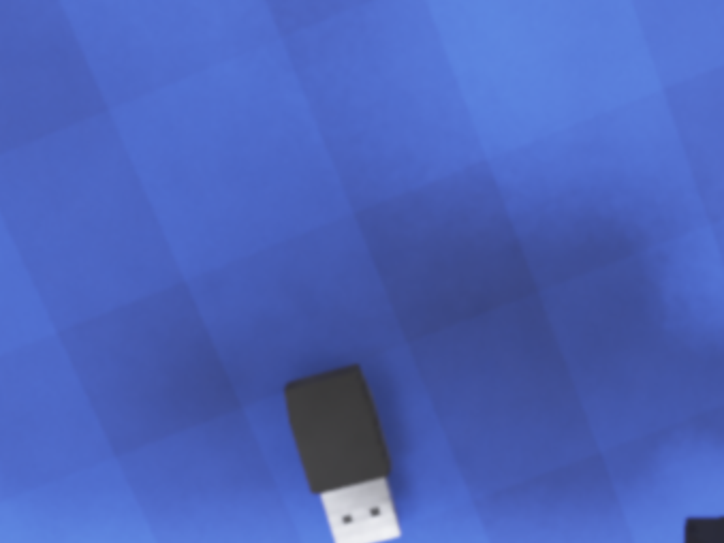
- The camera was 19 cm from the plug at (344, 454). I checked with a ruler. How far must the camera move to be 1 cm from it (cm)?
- 18 cm
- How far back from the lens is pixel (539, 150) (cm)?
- 18.6 cm
